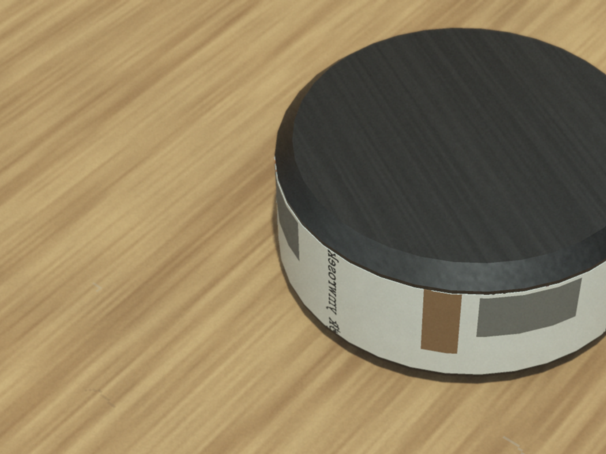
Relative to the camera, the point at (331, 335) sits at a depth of 31.6 centimeters.
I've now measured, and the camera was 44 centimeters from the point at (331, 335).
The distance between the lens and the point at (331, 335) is 44 centimeters.
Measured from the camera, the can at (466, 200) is 41.1 centimeters away.
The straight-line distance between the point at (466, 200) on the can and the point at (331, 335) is 6.3 centimeters.
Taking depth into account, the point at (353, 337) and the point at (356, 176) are 4.9 centimeters apart.
